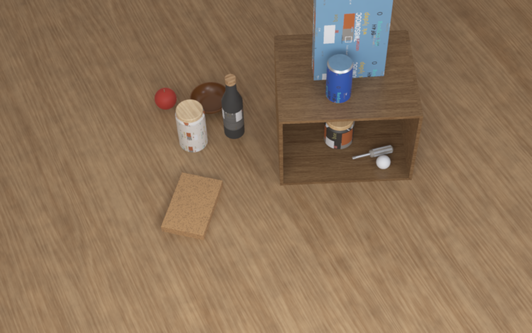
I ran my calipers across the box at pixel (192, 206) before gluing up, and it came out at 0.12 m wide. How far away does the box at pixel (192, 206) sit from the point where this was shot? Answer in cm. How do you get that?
Real size = 12.0 cm (given)
Edge pixels: (172, 198), (213, 213)
Apparent size = √((213 − 172)² + (213 − 198)²) = 44 px
Focal length ≈ 910 px
Depth = focal length × real size / apparent size = 910 × 12.0 / 44 = 248.2 cm
